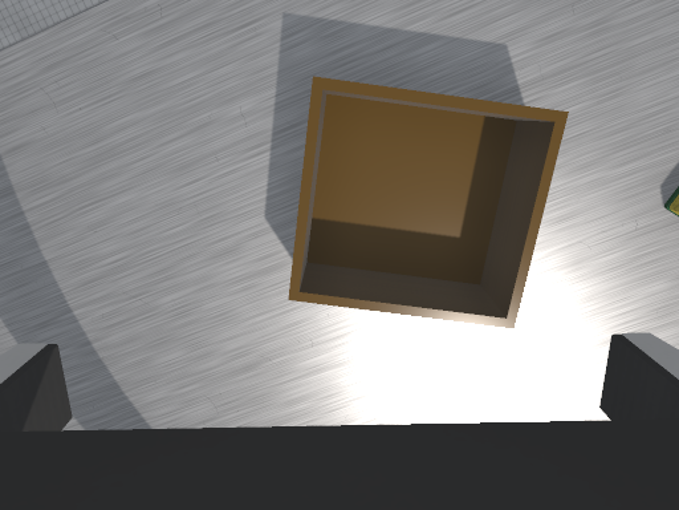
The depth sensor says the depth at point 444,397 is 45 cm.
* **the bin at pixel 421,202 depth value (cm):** 40
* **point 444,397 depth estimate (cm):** 45
